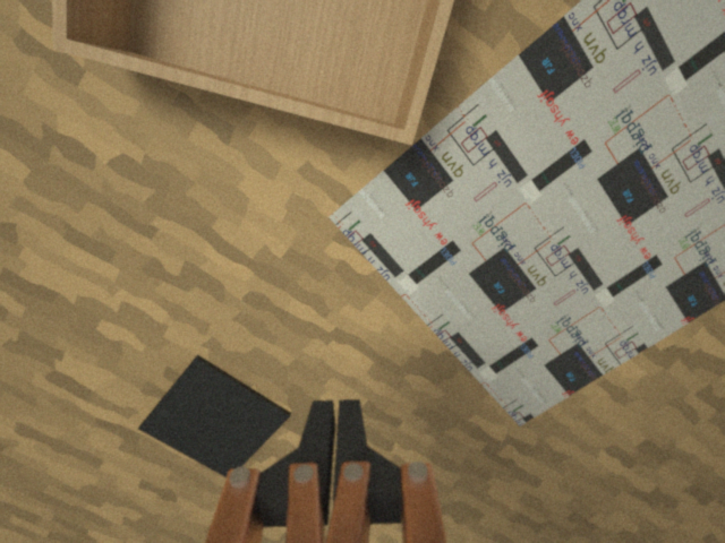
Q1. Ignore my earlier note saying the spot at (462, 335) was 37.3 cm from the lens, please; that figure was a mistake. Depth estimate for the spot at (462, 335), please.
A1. about 28.3 cm

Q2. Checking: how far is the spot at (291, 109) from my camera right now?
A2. about 17.8 cm

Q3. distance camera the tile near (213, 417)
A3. about 30 cm

